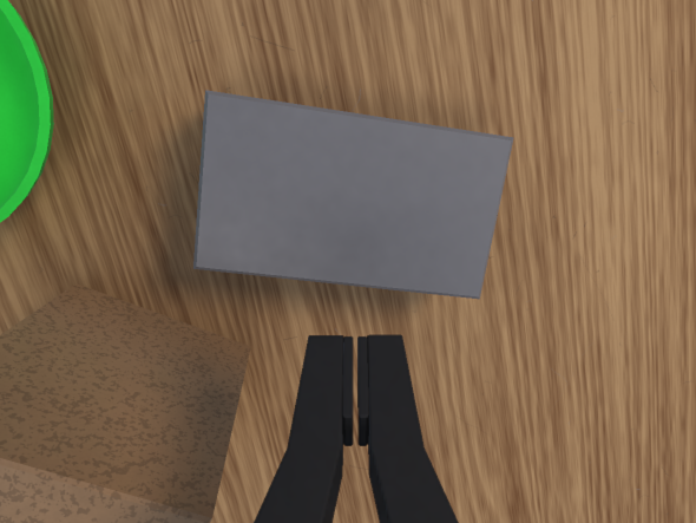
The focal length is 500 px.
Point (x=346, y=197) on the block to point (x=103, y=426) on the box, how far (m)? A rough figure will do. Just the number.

0.09

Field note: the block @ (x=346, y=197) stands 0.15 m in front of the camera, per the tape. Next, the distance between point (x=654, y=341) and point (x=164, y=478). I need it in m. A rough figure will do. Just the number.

0.2

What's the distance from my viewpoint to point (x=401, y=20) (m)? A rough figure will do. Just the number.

0.17

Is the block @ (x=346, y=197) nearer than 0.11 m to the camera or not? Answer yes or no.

No

